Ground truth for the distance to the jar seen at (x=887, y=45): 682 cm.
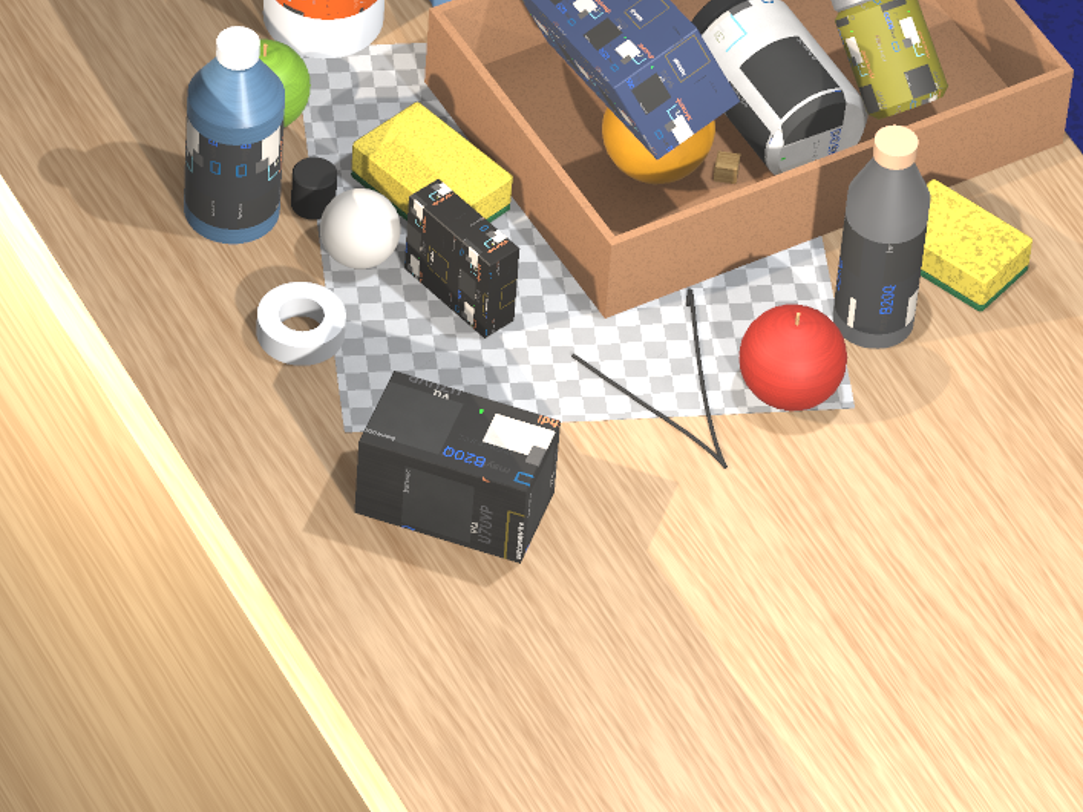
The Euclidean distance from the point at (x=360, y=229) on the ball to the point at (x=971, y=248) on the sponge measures 55 cm.
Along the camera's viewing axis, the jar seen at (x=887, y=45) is 682 cm out.
